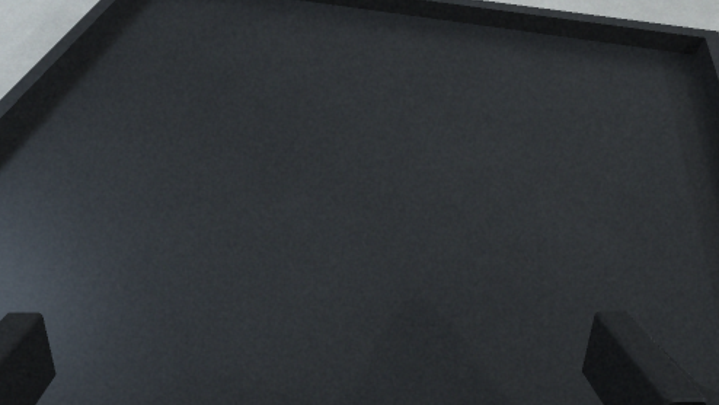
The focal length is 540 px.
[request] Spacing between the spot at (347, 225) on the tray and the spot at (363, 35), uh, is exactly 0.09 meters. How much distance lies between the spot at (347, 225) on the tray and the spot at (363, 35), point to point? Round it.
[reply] You said it's 0.09 meters.
